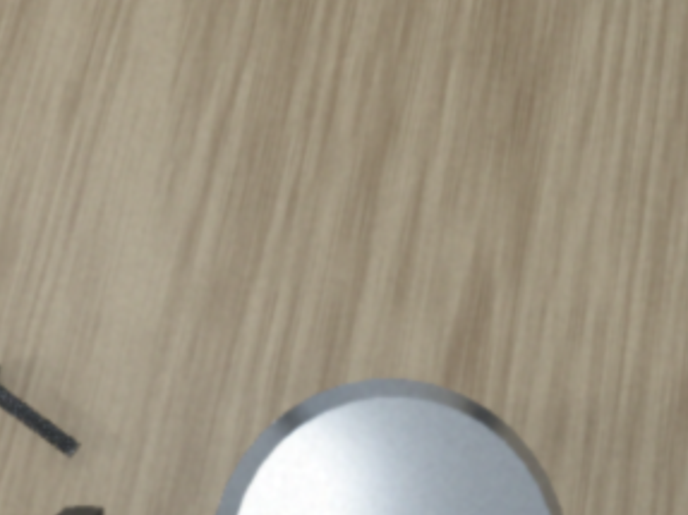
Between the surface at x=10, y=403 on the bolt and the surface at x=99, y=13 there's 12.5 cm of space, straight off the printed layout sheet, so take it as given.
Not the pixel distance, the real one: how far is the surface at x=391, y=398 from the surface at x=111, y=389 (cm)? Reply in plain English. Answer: It comes to 12.7 cm.
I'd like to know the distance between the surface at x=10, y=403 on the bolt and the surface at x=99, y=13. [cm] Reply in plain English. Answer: Using the given value, 12.5 cm.
